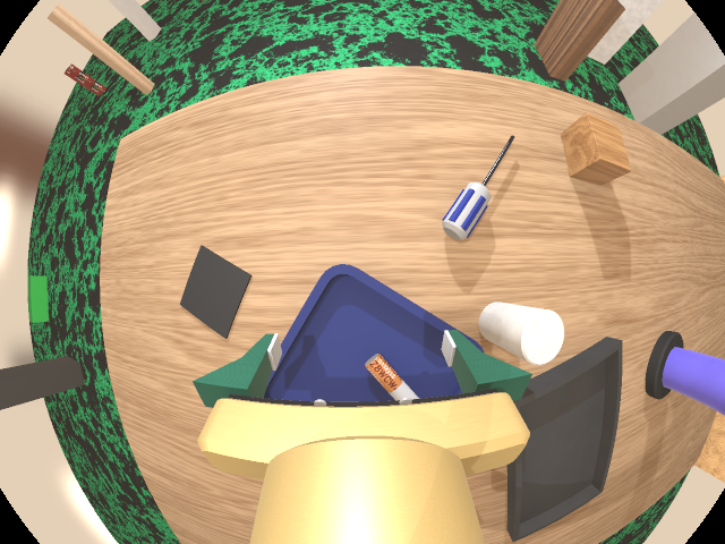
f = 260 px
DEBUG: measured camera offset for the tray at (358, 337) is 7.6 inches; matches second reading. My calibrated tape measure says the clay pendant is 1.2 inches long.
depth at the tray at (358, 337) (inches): 7.6
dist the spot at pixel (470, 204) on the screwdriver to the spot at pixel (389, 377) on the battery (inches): 5.4
